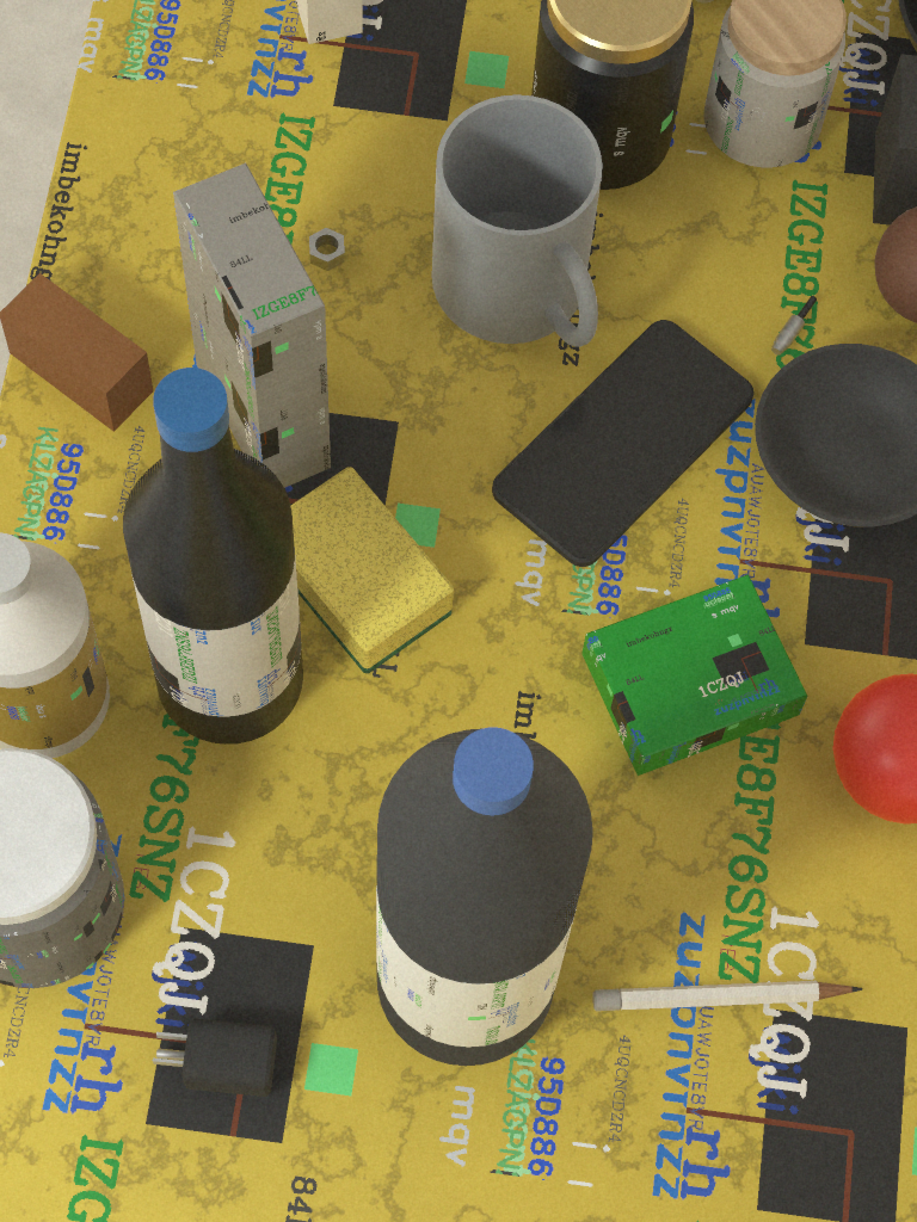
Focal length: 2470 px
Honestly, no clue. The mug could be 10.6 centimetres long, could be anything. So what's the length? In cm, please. 13.7 centimetres
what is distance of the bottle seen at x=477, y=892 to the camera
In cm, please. 97.5 centimetres
